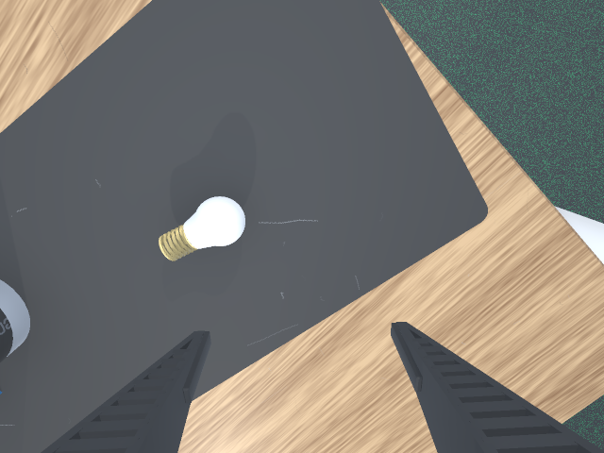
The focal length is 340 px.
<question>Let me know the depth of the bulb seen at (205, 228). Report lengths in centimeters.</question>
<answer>17.8 cm</answer>
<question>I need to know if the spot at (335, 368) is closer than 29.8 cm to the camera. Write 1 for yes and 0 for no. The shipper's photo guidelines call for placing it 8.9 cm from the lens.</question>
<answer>1</answer>
